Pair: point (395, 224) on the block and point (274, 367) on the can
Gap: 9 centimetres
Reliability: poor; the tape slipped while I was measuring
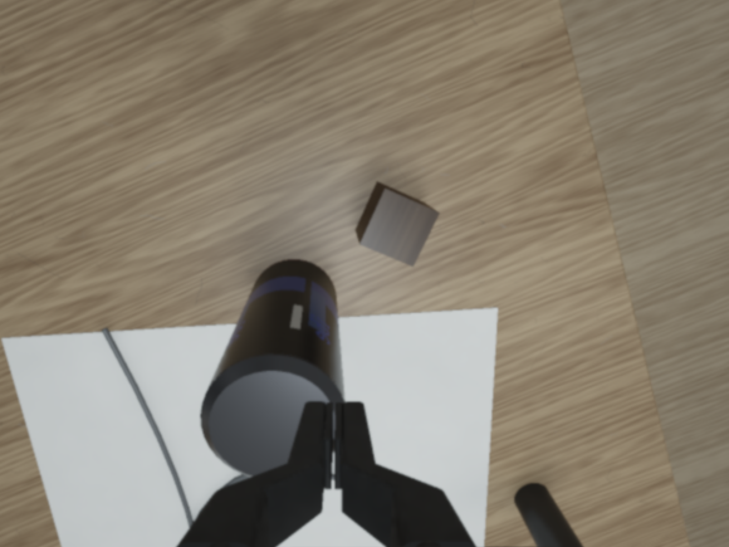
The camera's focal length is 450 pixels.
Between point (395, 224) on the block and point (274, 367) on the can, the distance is 12 centimetres.
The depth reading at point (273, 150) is 26 centimetres.
